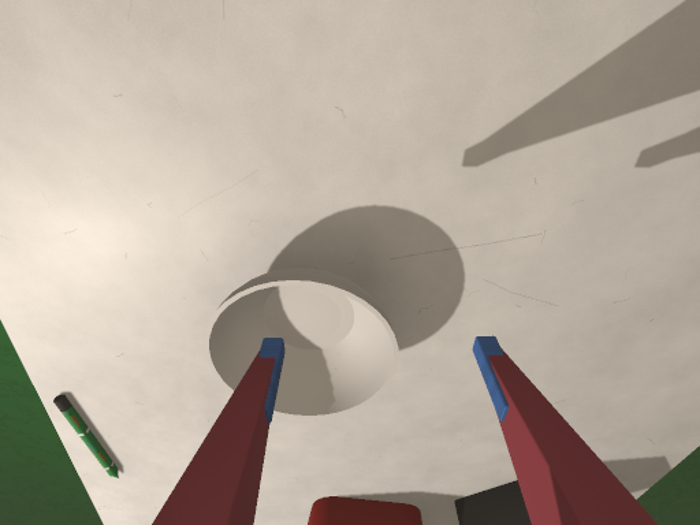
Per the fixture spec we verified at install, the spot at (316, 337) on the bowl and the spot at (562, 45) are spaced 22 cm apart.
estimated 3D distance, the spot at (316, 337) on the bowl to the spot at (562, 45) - 22 cm
